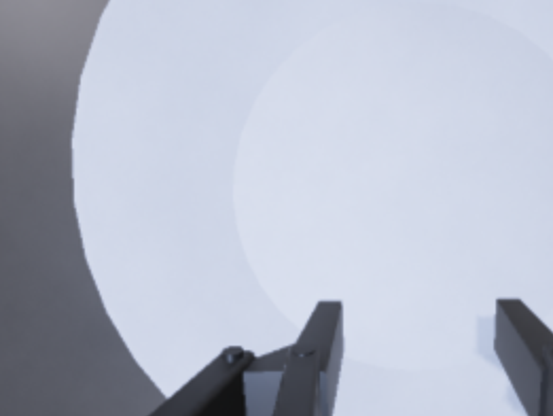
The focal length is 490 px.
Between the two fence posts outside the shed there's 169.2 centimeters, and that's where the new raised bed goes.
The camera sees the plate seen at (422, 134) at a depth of 18.9 centimeters.
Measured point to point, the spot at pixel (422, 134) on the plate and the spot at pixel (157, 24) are 10.4 centimeters apart.
